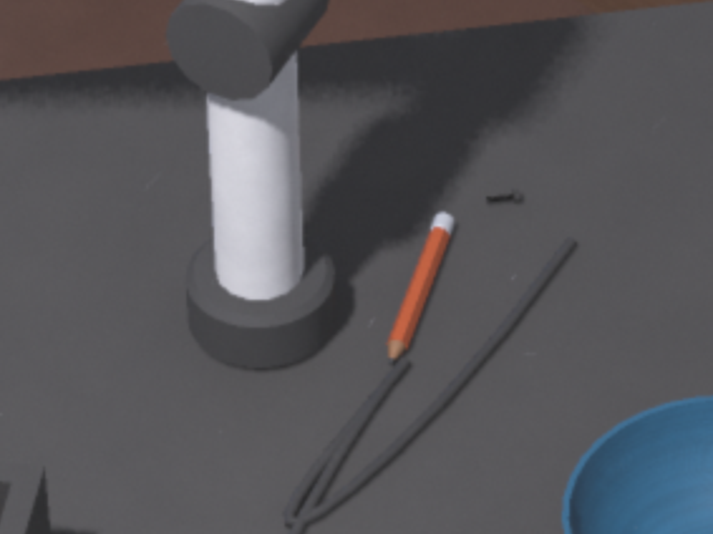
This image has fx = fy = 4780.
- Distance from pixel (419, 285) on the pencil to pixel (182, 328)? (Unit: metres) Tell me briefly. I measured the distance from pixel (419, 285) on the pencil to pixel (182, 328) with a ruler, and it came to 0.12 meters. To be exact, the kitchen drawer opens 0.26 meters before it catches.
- 0.12 meters
